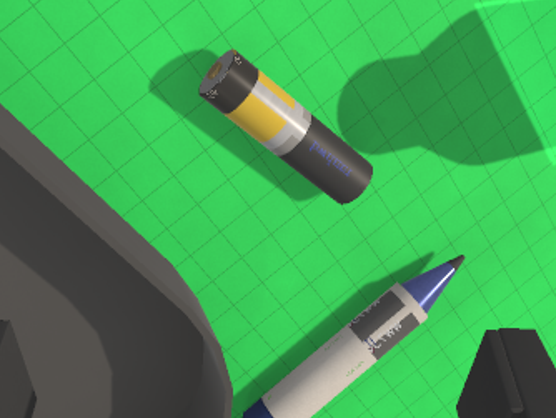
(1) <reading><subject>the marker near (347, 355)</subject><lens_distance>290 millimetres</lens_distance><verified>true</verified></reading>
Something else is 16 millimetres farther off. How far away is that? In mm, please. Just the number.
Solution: 306
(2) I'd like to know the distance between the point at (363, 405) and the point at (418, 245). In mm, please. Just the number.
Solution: 83
